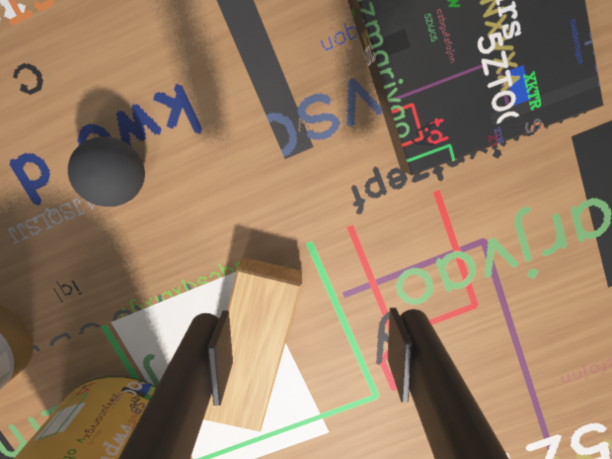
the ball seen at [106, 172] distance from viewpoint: 16.6 cm
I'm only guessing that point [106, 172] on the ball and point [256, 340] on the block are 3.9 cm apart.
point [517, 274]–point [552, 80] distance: 9.5 cm
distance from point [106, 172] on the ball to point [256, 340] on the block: 9.9 cm
